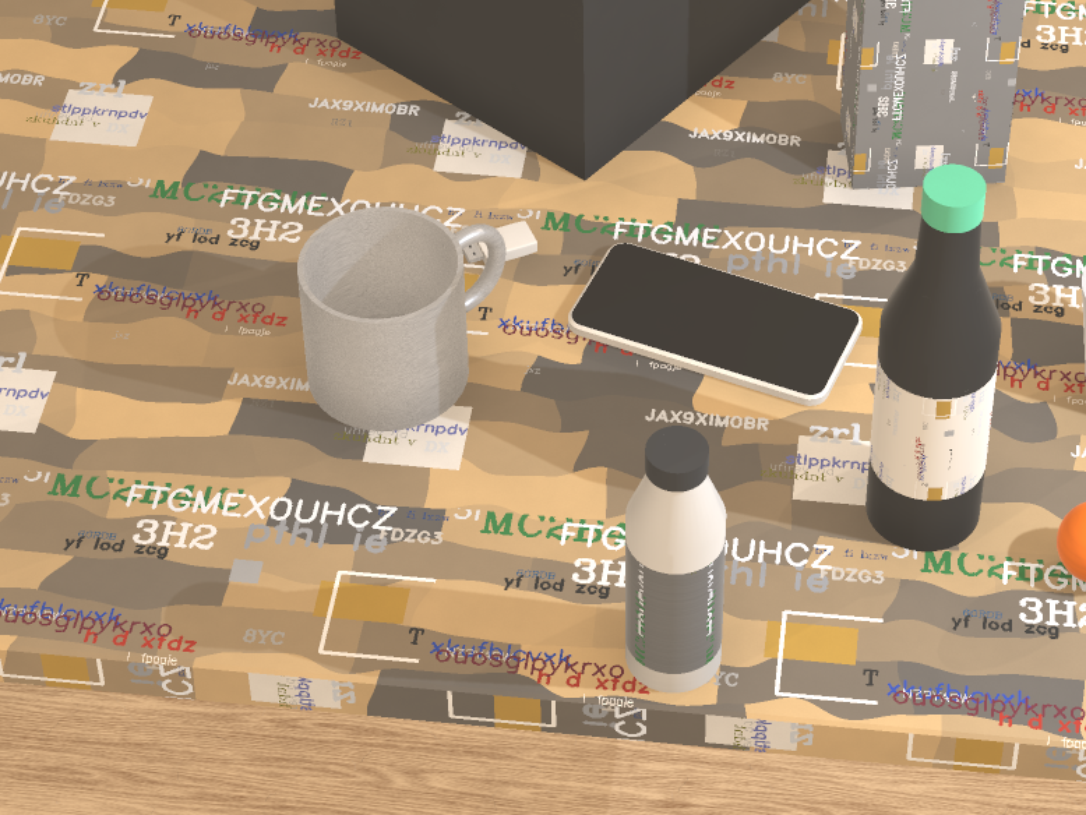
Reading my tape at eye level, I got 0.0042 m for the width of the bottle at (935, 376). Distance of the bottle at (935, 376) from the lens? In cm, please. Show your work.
0.0042 m can't be right, so I'll go by the picture.
Actual size ≈ 5.9 cm
Endpoints: (878, 351), (997, 364)
Size in the image = √((997 - 878)² + (364 - 351)²) = 120 px
Focal length ≈ 3090 px
Distance = focal length · actual size / size in the image = 3090 · 5.9 / 120 = 151.9 cm
